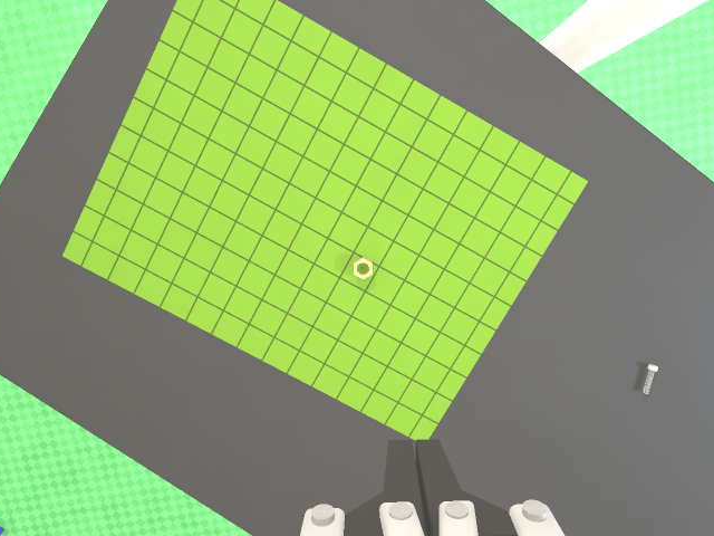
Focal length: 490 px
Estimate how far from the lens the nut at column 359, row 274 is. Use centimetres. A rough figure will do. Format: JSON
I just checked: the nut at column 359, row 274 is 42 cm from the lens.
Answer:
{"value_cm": 42}
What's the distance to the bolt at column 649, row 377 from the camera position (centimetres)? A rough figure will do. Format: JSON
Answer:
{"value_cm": 43}
